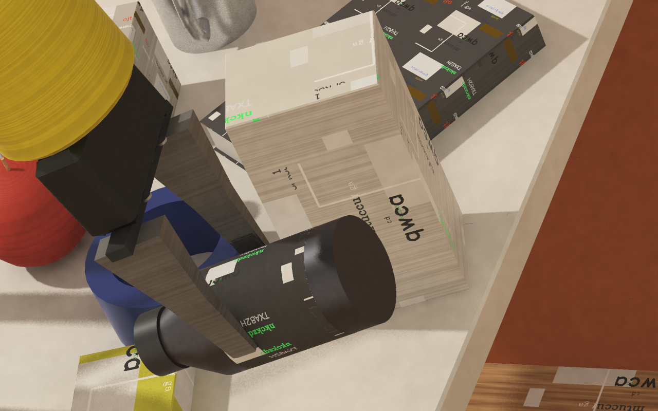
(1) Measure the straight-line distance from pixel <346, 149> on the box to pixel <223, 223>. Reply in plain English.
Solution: That's roughly 14.6 in.
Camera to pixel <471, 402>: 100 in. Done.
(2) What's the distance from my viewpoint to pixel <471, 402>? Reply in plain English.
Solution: 100 in from the camera.
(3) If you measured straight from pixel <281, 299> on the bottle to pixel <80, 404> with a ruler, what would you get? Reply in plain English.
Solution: 19.9 in
